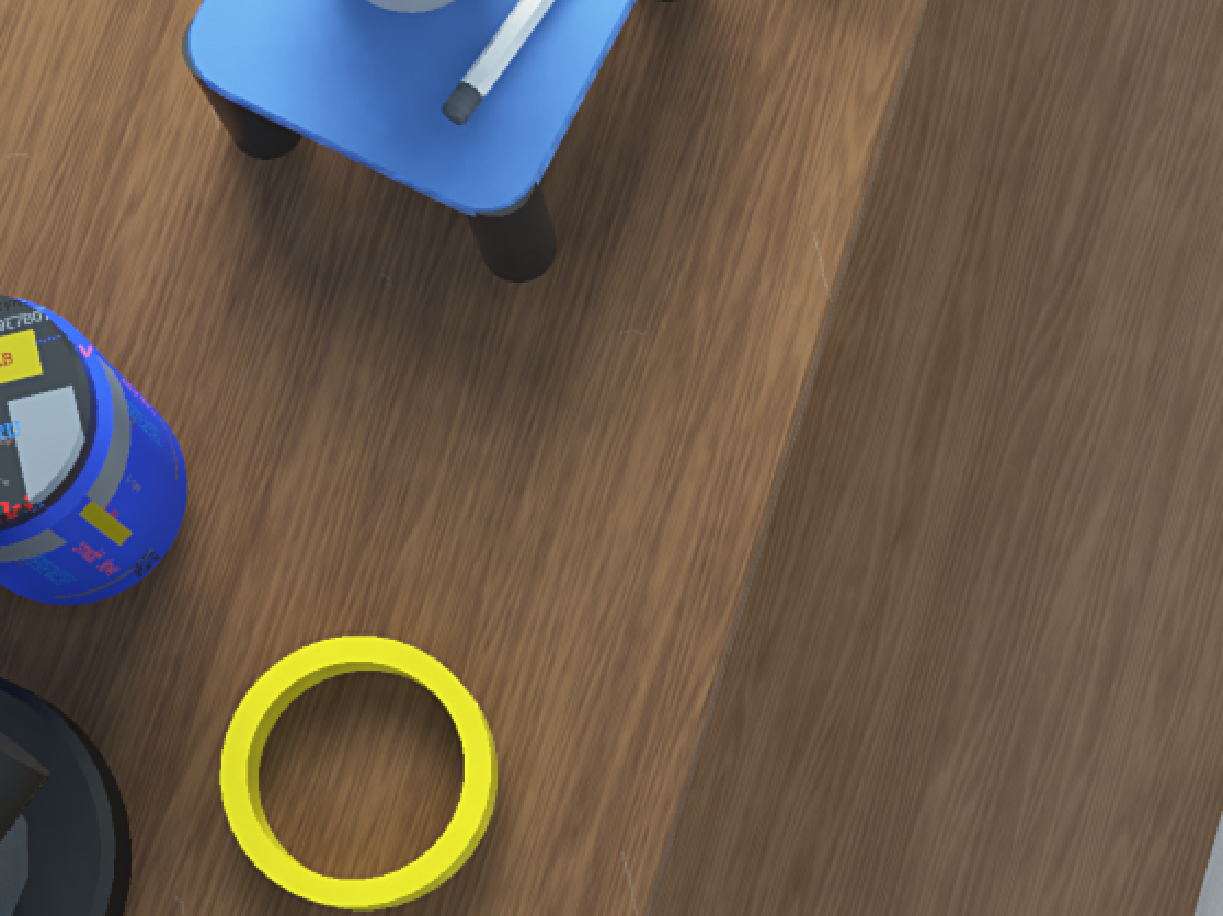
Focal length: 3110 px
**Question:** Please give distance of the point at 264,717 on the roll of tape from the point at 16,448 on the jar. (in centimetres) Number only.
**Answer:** 15.6

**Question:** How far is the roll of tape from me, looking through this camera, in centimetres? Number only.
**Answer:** 108.5

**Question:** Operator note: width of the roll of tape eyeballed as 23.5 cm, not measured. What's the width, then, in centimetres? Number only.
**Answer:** 9.5

